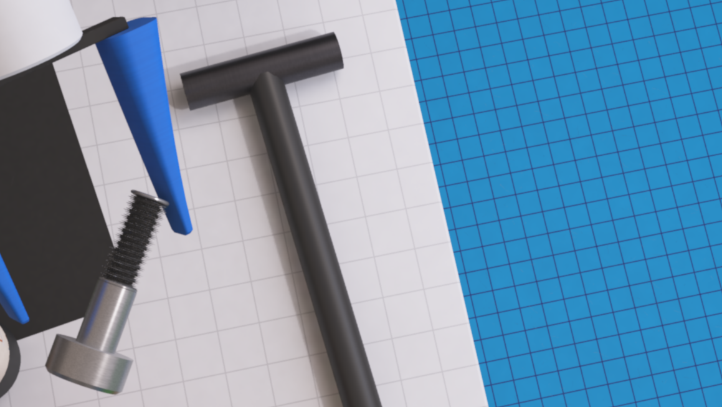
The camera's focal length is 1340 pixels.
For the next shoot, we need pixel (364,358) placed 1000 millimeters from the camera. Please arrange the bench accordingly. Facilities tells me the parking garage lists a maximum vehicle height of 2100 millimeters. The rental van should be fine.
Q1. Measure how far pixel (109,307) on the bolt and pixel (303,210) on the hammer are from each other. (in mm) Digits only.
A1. 290

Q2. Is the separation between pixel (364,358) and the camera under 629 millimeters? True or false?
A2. false

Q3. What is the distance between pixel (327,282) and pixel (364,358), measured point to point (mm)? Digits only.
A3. 55

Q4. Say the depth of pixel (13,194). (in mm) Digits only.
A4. 911

